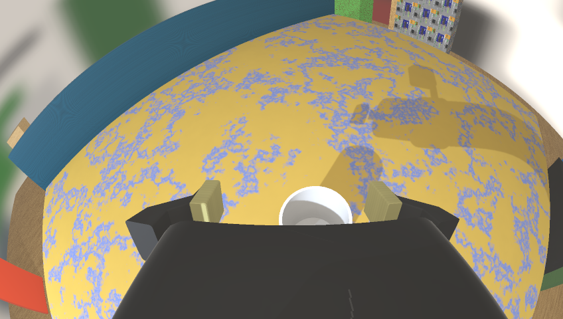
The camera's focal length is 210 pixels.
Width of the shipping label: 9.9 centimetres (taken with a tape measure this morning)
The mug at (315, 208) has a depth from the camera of 23.9 centimetres.
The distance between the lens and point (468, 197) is 24.3 centimetres.
